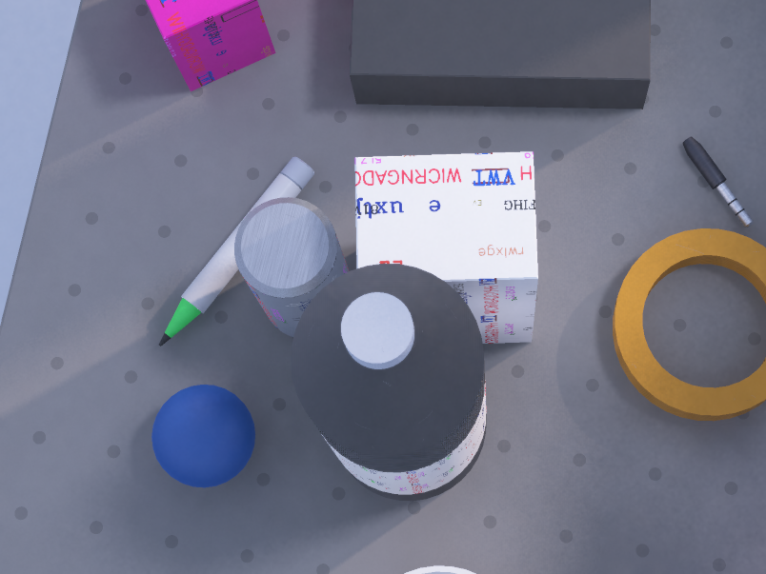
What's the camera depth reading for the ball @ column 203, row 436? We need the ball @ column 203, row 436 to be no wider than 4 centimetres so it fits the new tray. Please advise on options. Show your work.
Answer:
True size ≈ 5.5 cm
Edge pixels: (167, 400), (239, 471)
Apparent size = √((239 - 167)² + (471 - 400)²) = 101 px
Focal length ≈ 1970 px
Depth = focal length × true size / apparent size = 1970 × 5.5 / 101 = 107.3 cm
